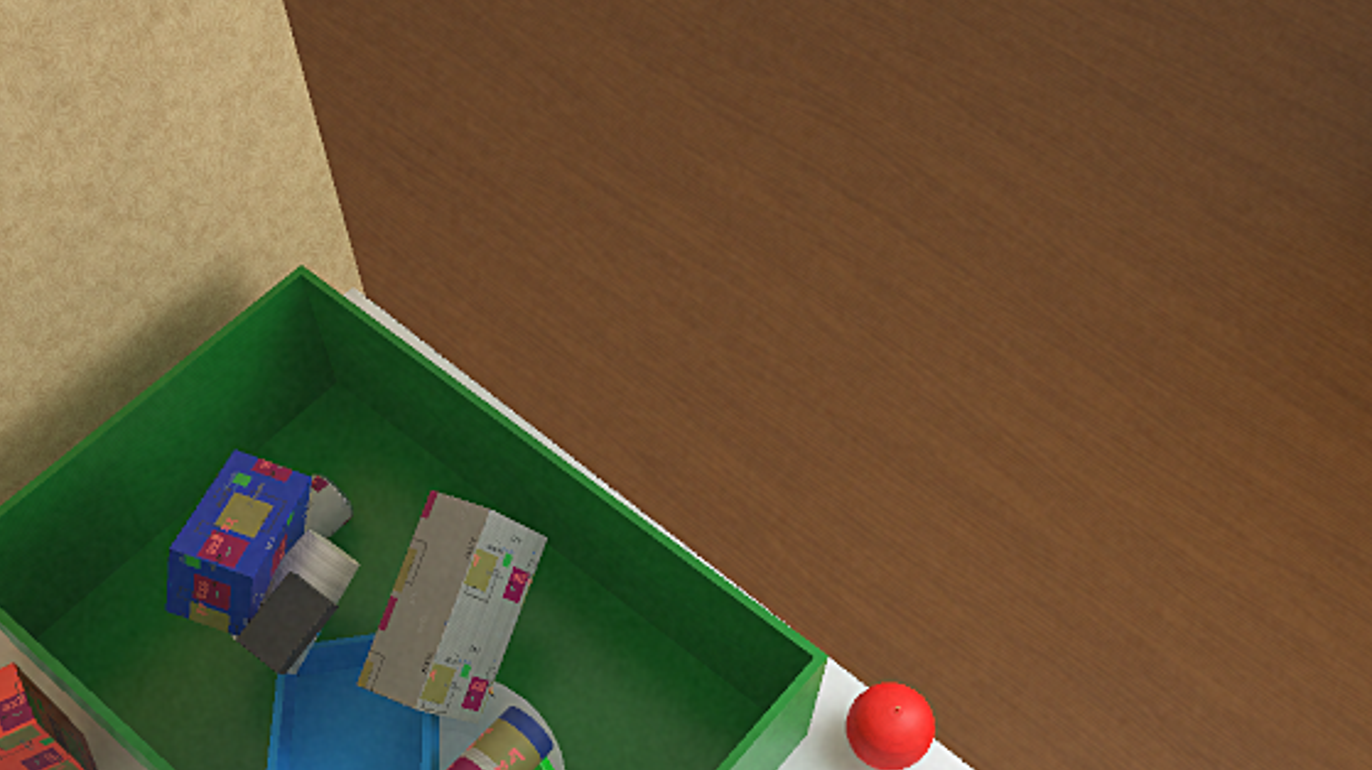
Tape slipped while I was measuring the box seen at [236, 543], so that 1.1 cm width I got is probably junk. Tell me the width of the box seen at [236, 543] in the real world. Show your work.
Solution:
Depth: about 112.9 cm
Edge pixels: (191, 516), (276, 566)
Size in pixels = sqrt((276 - 191)^2 + (566 - 516)^2) = 99 px
Focal length: about 1410 px
Actual size = depth * size in pixels / focal length = 112.9 * 99 / 1410 = 7.9 cm
